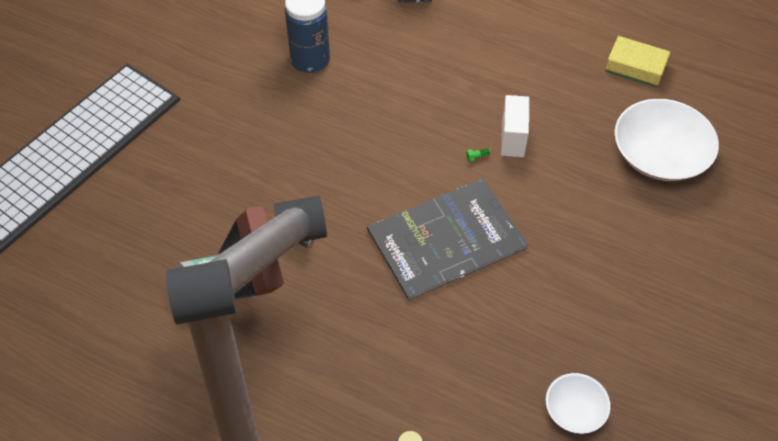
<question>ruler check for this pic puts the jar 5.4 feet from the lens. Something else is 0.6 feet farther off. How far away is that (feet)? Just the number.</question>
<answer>6</answer>
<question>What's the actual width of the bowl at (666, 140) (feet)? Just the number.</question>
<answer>0.5</answer>
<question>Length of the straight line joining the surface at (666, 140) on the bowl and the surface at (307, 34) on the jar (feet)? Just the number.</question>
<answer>2.1</answer>
